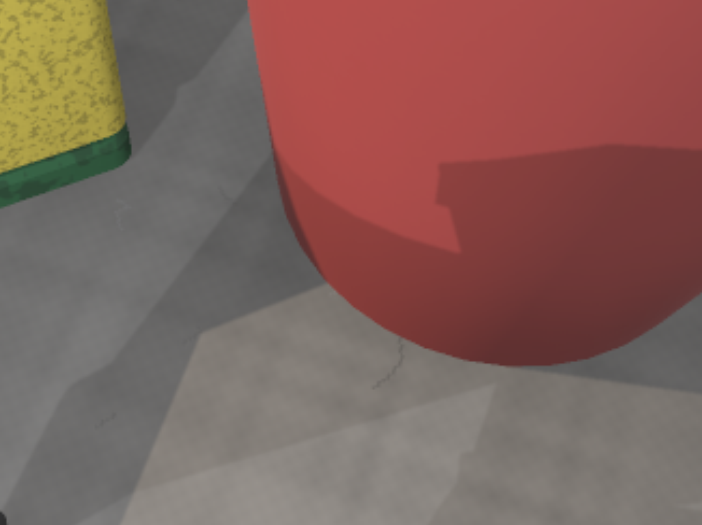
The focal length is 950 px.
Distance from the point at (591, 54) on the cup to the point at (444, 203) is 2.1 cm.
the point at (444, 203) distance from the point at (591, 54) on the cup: 2.1 cm
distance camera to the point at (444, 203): 7.1 cm
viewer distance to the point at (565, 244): 7.1 cm
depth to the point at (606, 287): 7.8 cm
